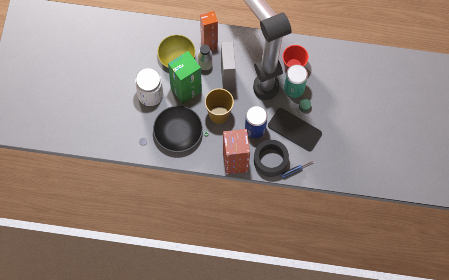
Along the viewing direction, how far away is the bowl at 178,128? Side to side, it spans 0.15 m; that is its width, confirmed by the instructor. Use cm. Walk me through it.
Physical size = 15.0 cm (given)
Edge pixels: (153, 128), (202, 128)
Size in pixels = 202 − 153 = 49 px
Focal length ≈ 1040 px
Depth = focal length × physical size ÷ size in pixels = 1040 × 15.0 ÷ 49 = 318.4 cm
